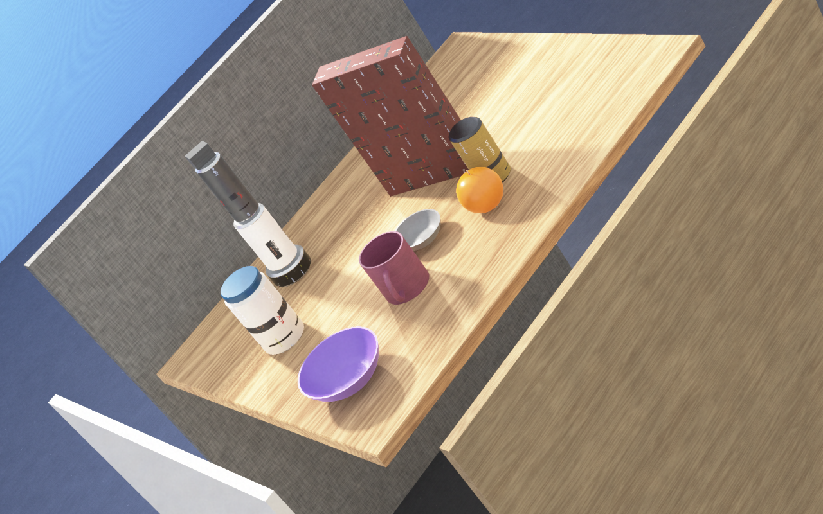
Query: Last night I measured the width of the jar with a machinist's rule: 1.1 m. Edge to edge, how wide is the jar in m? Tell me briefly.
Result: 1.1 m can't be right. It looks like about 0.08 m.
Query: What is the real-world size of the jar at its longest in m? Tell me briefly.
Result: Roughly 0.17 m at its longest.
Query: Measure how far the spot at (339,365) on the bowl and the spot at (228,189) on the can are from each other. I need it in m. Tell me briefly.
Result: Around 0.4 m.
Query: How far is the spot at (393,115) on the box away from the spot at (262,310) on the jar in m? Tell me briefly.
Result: approx 0.43 m
